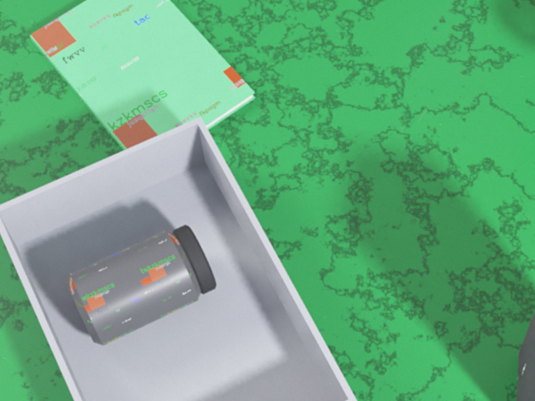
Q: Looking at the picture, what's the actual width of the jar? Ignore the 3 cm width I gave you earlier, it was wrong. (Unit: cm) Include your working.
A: Depth ≈ 106.4 cm
Endpoints: (126, 249), (158, 318)
Size in pixels = √((158 - 126)² + (318 - 249)²) = 76 px
Focal length ≈ 1240 px
Real size = depth · size in pixels / focal length = 106.4 · 76 / 1240 = 6.5 cm
